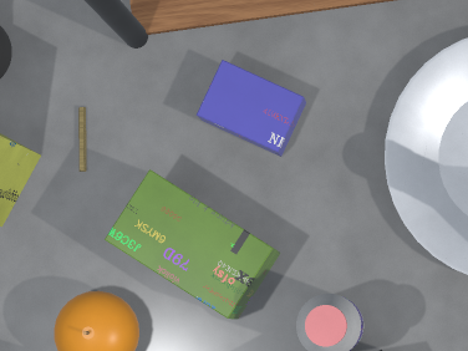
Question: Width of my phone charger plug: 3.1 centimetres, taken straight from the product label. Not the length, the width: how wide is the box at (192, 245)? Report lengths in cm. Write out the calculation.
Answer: Depth ≈ 103.9 cm
Edge pixels: (170, 280), (214, 211)
Size in the image = √((214 - 170)² + (280 - 211)²) = 82 px
Focal length ≈ 1360 px
Real size = depth · size in the image / focal length = 103.9 · 82 / 1360 = 6.3 cm
